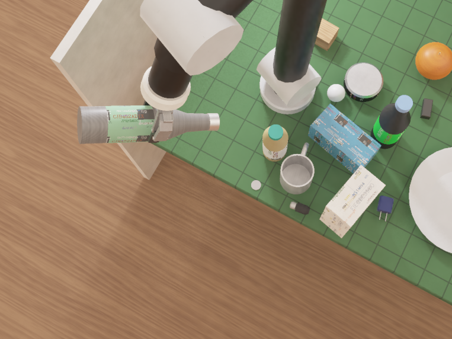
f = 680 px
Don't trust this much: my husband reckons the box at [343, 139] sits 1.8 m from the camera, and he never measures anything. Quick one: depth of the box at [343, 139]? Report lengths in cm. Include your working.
Real size ≈ 8.3 cm
Edges: (331, 154), (355, 124)
Size in pixels = √((355 − 331)² + (154 − 124)²) = 38 px
Distance = focal length × real size / size in pixels = 680 × 8.3 / 38 = 148.5 cm
